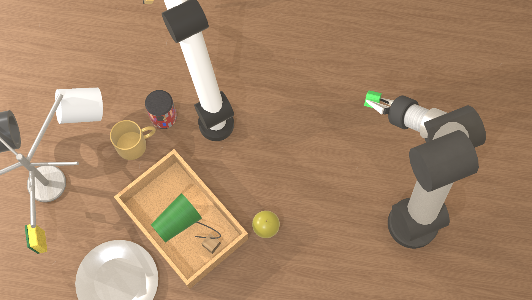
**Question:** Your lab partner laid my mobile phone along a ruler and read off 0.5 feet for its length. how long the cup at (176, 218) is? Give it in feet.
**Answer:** 0.4 feet.

